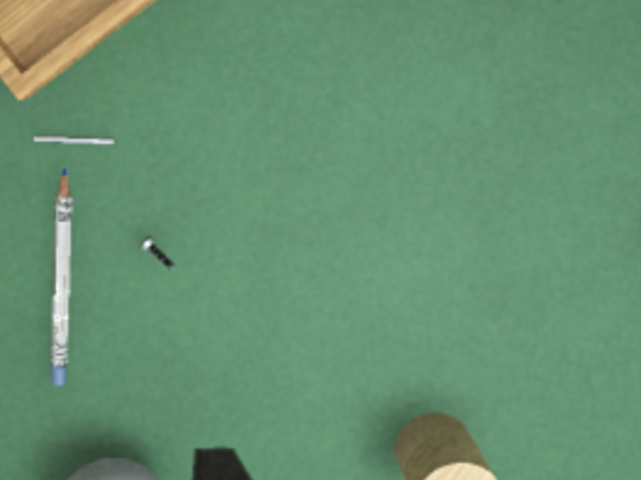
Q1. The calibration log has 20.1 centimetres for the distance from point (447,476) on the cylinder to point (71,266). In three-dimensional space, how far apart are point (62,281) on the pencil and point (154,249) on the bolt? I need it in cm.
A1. Approximately 4.7 centimetres

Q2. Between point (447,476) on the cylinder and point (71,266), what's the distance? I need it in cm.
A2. 20.1 centimetres

